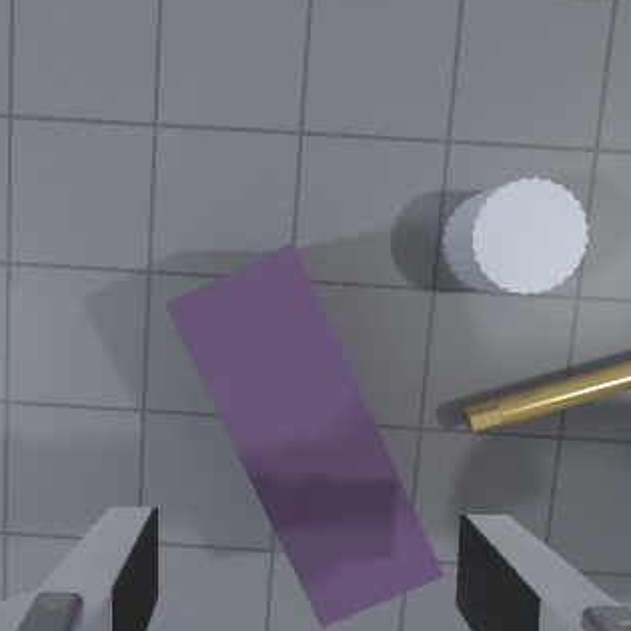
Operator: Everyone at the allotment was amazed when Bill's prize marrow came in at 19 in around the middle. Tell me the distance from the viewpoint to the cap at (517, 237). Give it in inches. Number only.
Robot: 7.5
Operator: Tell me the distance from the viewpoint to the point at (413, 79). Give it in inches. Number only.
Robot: 8.5
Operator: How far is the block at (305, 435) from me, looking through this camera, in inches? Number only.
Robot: 6.5
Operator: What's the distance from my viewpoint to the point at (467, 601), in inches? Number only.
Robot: 5.2
